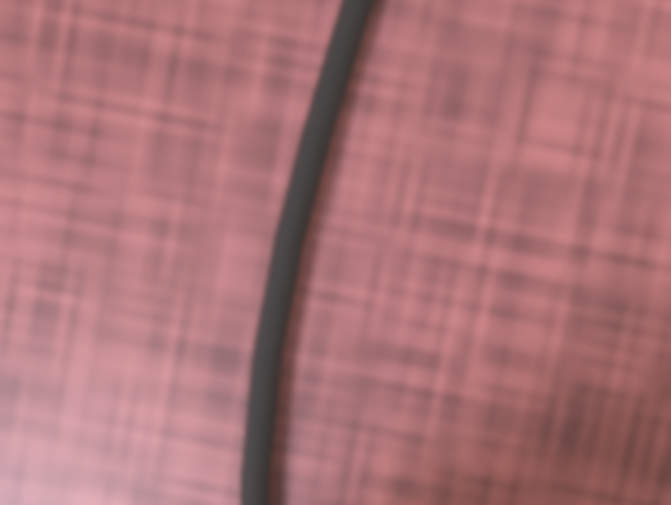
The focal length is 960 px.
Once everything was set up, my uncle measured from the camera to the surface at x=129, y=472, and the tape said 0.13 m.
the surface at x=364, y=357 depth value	0.125 m
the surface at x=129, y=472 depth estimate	0.13 m
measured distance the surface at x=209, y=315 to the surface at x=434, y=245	0.031 m
